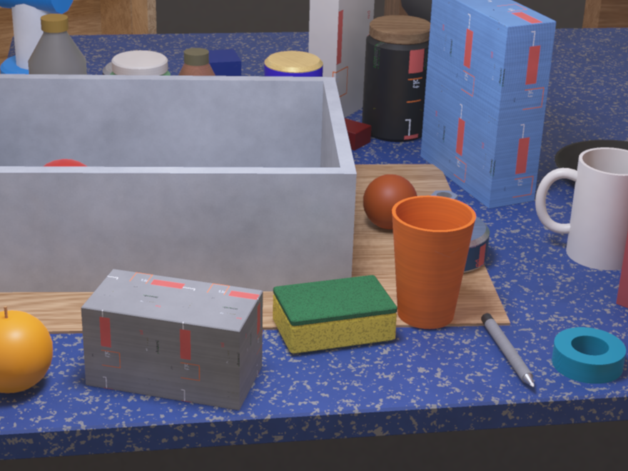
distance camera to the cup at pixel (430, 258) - 103cm
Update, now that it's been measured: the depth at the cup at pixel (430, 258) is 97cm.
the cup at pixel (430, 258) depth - 97cm
